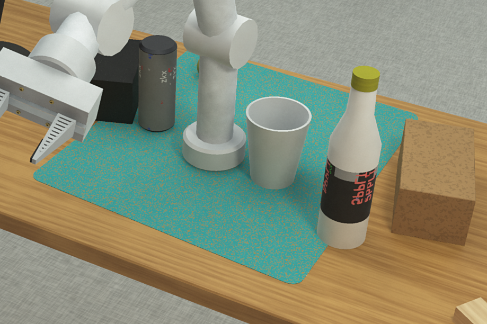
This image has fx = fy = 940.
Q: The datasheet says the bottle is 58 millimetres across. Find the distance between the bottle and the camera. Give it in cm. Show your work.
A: True size ≈ 5.8 cm (given)
Edges: (327, 153), (378, 161)
Size in the image = sqrt((378 - 327)^2 + (161 - 153)^2) = 52 px
Distance = focal length * true size / size in the image = 940 * 5.8 / 52 = 104.8 cm
